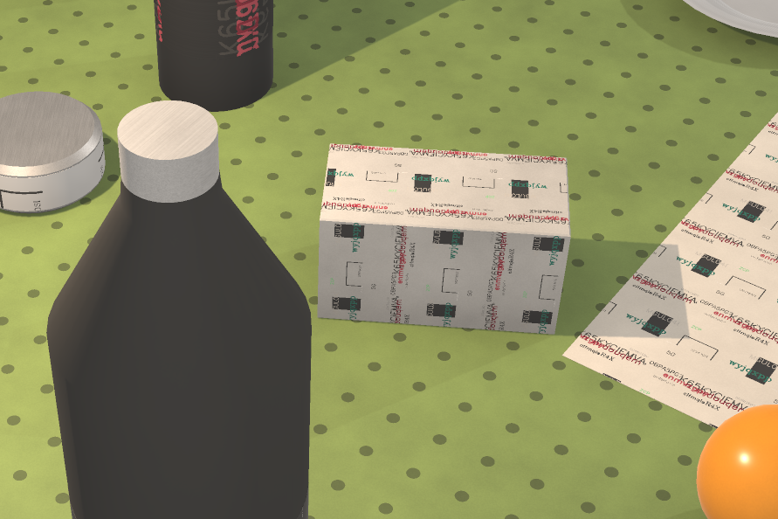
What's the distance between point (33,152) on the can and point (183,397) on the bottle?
~462 mm
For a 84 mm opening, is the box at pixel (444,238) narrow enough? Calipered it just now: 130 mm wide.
nope
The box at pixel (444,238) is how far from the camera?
~811 mm
